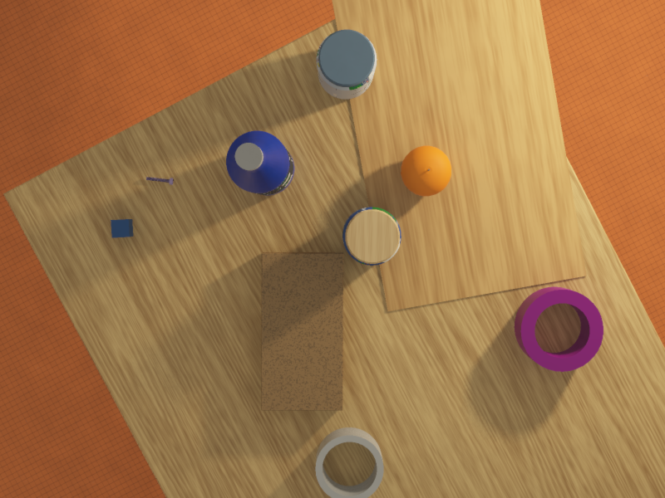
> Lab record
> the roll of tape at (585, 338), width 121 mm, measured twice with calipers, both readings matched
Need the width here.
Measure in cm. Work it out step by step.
True span = 12.1 cm (from the question)
No estimate is needed, so the answer is 12.1 cm.
